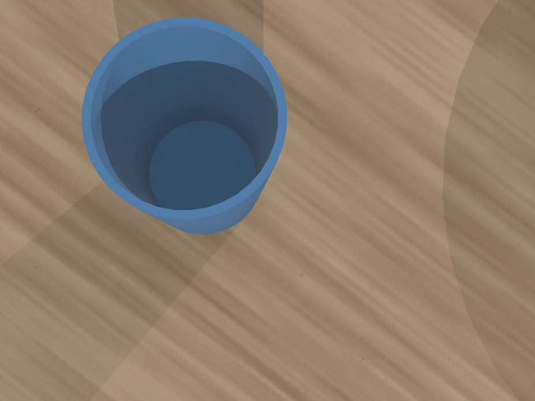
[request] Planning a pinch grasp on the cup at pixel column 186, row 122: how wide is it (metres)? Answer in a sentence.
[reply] The cup at pixel column 186, row 122 measures 0.068m across.
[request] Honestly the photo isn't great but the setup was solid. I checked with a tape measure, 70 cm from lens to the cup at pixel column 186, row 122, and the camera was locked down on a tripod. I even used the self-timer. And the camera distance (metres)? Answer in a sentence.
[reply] The range from the camera to the cup at pixel column 186, row 122 is 0.7m.
